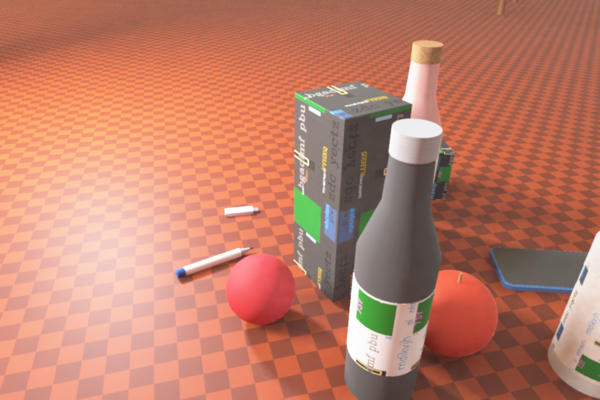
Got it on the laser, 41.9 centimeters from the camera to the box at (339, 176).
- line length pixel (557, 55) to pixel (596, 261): 125.4 centimeters
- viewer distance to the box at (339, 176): 41.9 centimeters
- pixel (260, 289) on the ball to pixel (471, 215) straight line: 35.1 centimeters
